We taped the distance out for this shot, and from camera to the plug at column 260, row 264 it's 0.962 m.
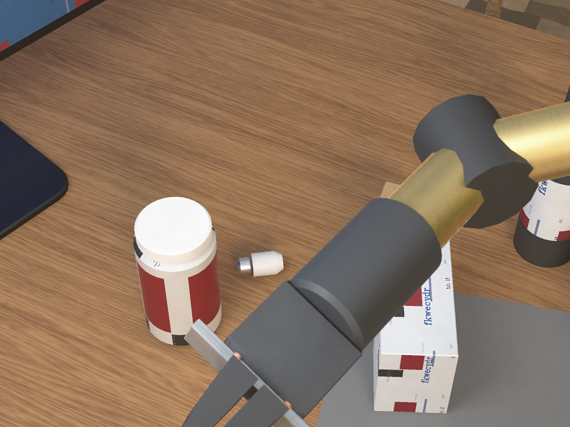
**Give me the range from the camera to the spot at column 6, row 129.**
about 1.087 m

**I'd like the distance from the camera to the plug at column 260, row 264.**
0.962 m

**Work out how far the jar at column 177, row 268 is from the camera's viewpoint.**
about 0.845 m

